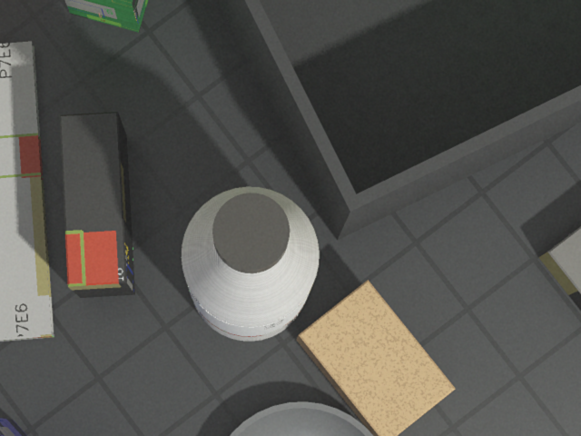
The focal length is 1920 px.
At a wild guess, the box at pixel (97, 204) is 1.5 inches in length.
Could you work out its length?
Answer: about 3.6 inches
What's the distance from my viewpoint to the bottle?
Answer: about 29.1 inches
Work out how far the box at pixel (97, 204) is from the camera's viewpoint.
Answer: about 35.6 inches
